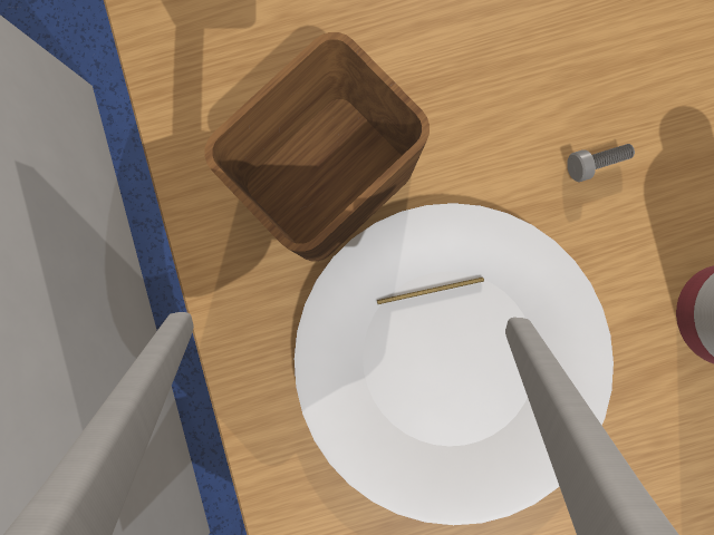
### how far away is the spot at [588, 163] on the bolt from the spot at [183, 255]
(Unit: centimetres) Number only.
26.1

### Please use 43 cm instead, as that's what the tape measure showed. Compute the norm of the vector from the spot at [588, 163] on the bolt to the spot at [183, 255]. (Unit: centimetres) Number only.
43

